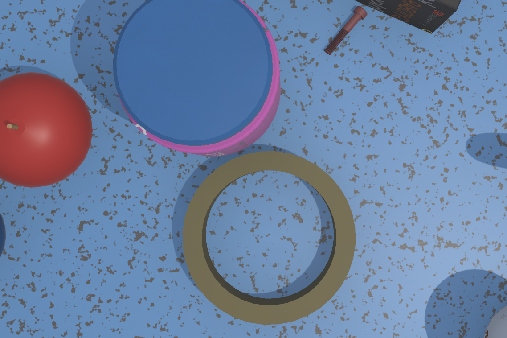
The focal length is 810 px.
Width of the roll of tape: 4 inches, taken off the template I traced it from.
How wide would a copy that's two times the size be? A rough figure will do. 8 inches
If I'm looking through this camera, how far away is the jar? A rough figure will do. 15 inches
